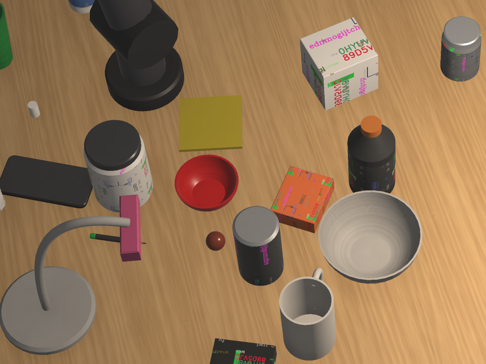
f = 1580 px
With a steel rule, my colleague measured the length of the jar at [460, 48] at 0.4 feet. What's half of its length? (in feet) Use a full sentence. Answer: Going by the figure you gave, it's 0.2 feet.
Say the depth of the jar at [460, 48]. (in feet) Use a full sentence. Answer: The jar at [460, 48] sits 9.2 feet from the camera.
